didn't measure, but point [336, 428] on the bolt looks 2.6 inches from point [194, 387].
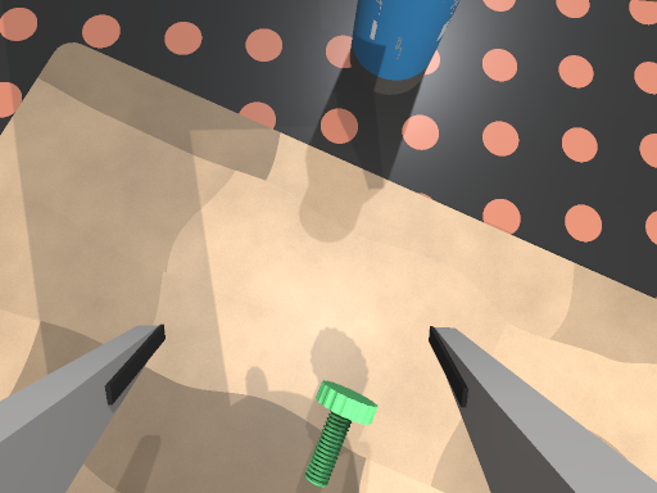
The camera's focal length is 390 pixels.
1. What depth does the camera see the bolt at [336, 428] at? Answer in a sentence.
The range from the camera to the bolt at [336, 428] is 7.1 inches.
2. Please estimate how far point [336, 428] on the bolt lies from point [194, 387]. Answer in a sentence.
Taking depth into account, point [336, 428] on the bolt and point [194, 387] are 3 inches apart.
